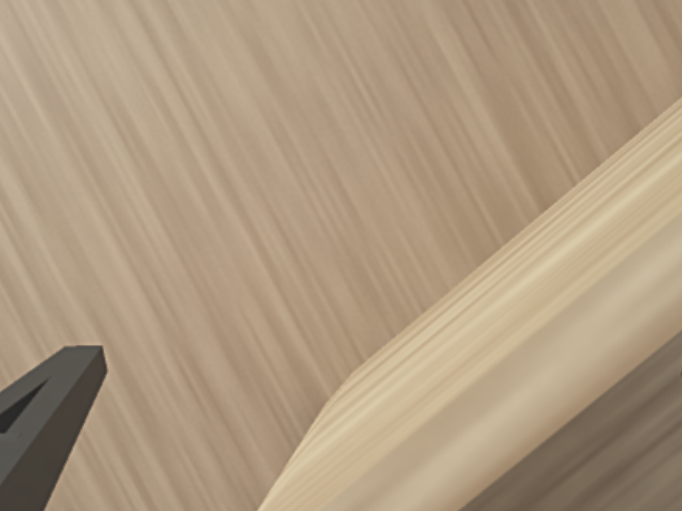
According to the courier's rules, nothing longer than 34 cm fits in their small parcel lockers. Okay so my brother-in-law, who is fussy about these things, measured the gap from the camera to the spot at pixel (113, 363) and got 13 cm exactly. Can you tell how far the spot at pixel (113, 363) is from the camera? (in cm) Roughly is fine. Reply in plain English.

Depth: 13 cm.

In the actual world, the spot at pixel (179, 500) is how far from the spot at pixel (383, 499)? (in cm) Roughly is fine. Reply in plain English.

Straight line: 9 cm.

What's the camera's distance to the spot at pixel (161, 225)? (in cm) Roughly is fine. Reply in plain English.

13 cm from the camera.

